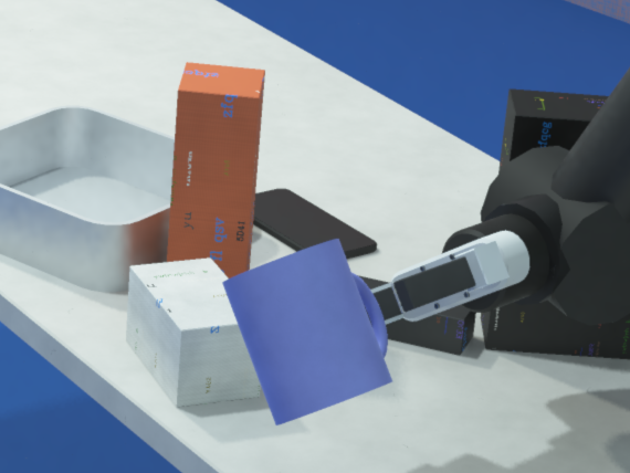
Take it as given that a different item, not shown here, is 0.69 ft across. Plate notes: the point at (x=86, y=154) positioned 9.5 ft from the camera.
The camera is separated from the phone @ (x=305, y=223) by 9.2 ft.
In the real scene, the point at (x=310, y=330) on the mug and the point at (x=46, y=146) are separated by 2.9 ft, point to point.
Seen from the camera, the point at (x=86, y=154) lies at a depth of 9.5 ft.
